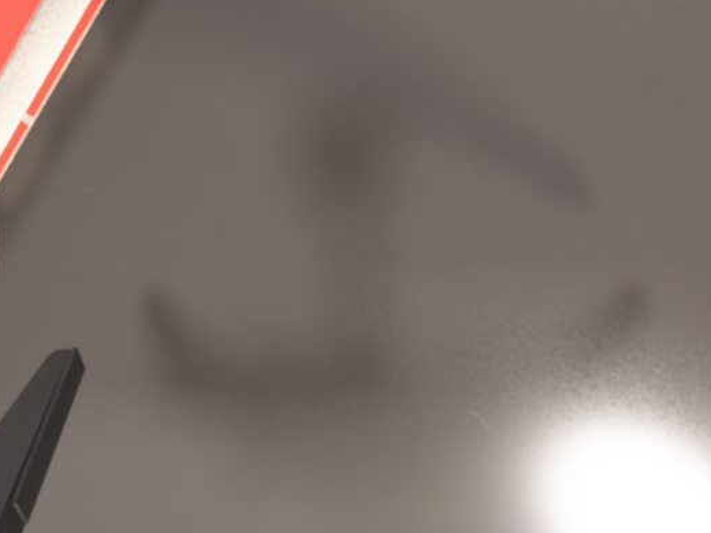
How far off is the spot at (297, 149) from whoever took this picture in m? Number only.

0.11

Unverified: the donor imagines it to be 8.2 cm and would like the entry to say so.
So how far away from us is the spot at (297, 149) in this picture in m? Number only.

0.11

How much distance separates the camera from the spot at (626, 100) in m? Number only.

0.11

